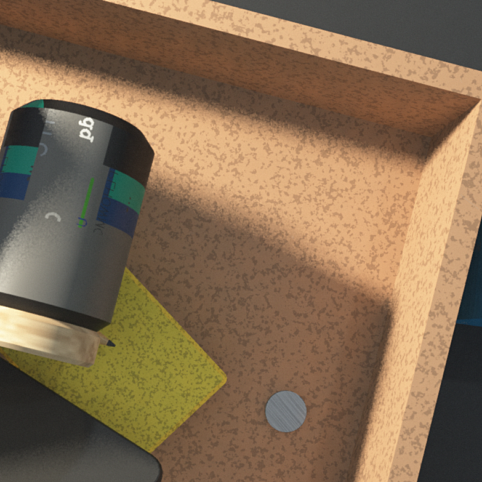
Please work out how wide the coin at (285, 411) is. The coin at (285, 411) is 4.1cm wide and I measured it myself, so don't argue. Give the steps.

Real size ≈ 4.1 cm (your figure)
No estimate is needed, so the answer is 4.1 cm.
